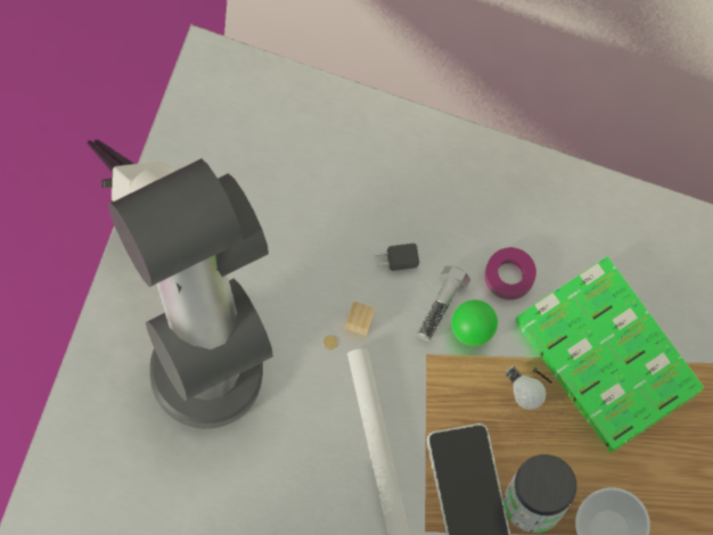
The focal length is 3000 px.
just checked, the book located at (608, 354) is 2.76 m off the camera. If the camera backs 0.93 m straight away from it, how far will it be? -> 3.69 m
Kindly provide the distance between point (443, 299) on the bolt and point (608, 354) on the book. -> ~0.16 m
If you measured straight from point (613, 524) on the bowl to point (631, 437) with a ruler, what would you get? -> ~0.08 m
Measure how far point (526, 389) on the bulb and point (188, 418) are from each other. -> ~0.31 m
